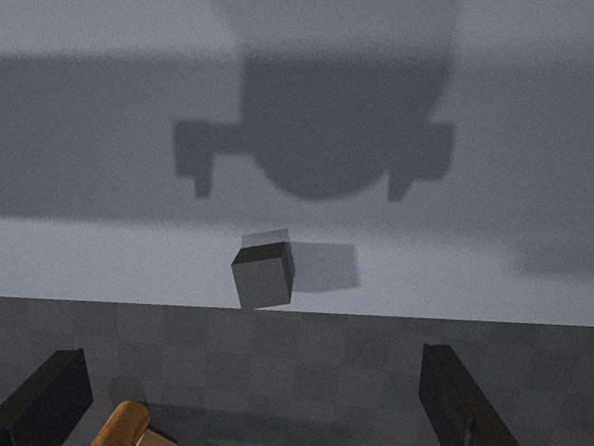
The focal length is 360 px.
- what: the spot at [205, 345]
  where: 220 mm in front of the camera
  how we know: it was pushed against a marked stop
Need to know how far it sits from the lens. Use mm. 220 mm
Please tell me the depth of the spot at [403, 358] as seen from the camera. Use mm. 217 mm
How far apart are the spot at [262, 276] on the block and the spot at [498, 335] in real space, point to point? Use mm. 145 mm
